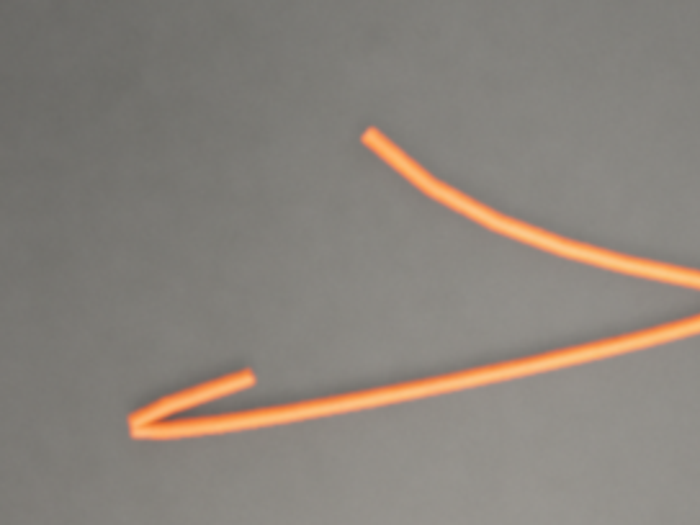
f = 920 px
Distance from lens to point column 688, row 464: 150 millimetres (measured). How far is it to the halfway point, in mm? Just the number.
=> 75
